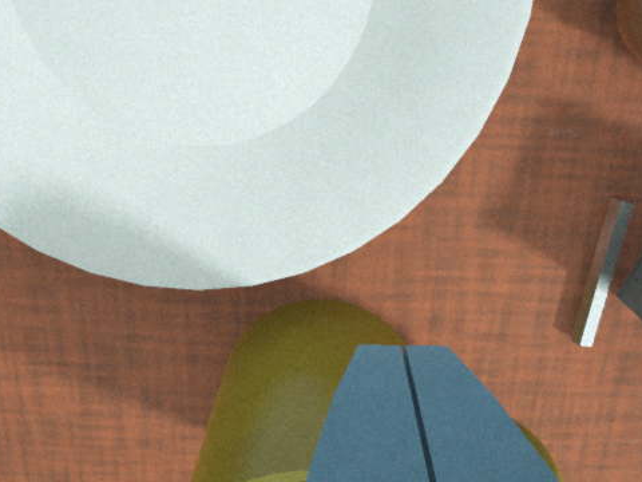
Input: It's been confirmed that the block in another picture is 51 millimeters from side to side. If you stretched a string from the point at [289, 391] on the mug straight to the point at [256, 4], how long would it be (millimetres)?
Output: 118
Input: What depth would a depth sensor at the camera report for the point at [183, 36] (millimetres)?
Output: 198
